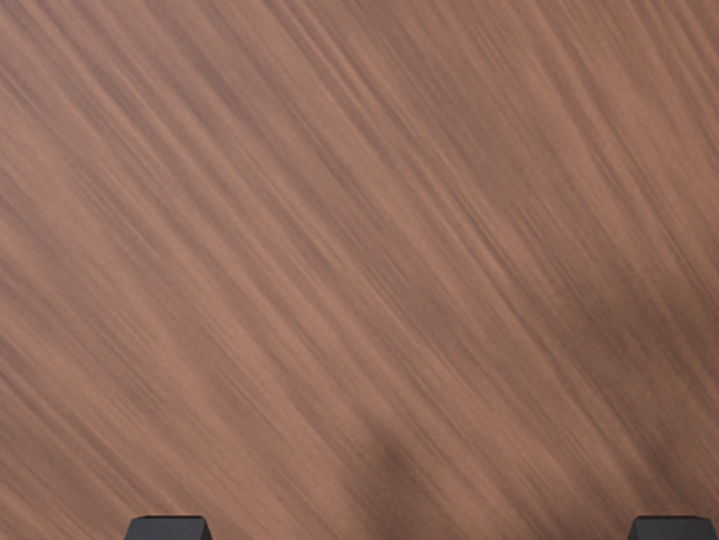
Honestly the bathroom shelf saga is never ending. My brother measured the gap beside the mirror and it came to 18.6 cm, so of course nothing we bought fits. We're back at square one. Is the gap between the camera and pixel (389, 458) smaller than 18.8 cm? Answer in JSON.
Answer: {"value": false}
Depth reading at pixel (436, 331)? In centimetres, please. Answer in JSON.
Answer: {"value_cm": 22}
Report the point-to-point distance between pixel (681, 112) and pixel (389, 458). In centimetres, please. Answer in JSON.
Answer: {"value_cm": 15.3}
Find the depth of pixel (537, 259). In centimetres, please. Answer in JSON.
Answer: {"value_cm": 22}
